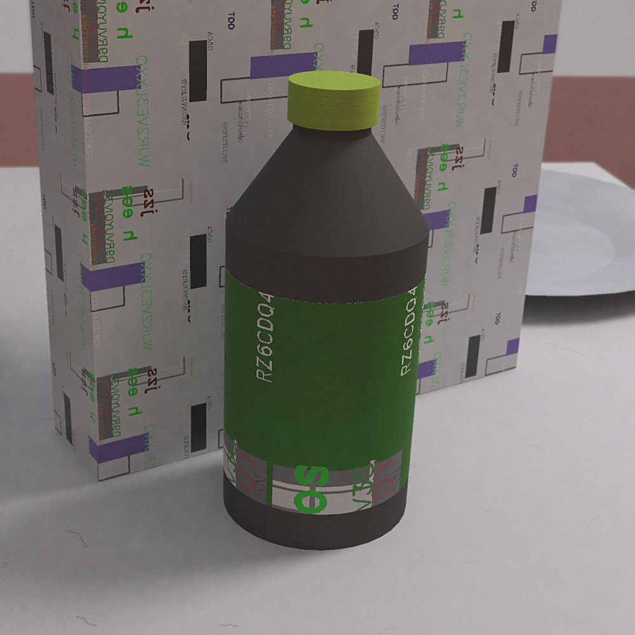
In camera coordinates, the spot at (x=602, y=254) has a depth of 67.8 cm.
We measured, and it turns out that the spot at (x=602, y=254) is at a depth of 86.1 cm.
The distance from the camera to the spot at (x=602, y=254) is 86.1 cm.
